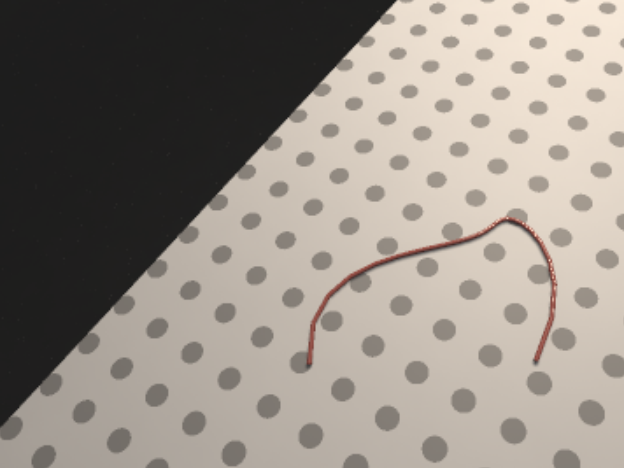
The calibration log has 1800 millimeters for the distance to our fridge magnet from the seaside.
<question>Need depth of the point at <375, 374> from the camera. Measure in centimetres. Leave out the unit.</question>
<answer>36.7</answer>
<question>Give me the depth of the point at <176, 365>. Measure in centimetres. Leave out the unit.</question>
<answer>40.6</answer>
